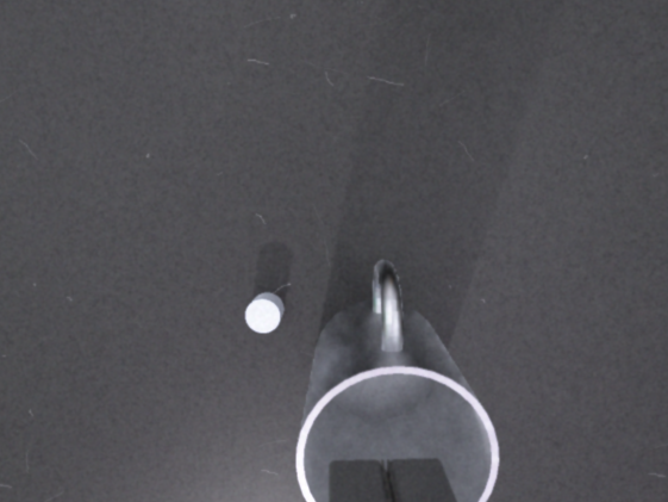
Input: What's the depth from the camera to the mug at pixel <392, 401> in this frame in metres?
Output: About 0.302 meters.
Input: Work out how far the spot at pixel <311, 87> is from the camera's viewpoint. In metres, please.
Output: About 0.278 meters.
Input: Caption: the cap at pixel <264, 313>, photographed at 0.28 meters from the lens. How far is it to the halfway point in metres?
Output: 0.14 meters.
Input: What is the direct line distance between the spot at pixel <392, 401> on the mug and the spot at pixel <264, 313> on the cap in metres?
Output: About 0.11 meters.
